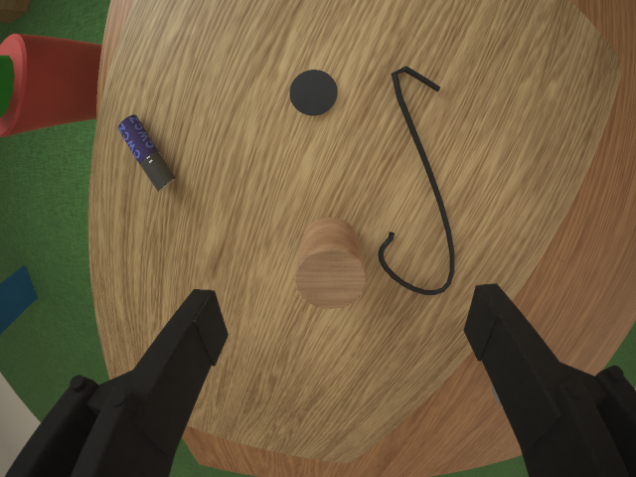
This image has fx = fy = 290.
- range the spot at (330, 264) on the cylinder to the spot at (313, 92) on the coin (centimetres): 9
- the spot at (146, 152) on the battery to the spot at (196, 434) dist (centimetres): 35.8
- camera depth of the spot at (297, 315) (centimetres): 20.1
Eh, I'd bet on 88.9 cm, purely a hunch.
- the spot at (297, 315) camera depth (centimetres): 20.1
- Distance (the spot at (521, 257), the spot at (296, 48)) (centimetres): 20.7
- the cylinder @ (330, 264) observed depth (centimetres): 13.4
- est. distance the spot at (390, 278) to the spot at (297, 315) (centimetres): 7.1
